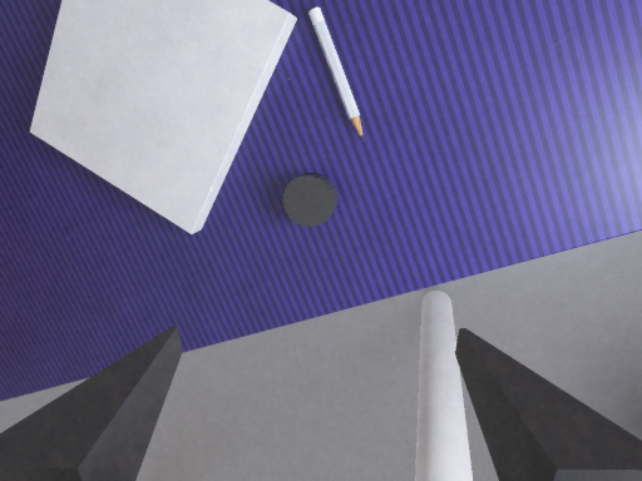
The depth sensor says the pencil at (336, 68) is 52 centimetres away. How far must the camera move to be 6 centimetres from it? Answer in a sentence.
That comes to 46 centimetres.

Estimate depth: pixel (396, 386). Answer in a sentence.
The camera is 195.7 centimetres from pixel (396, 386).

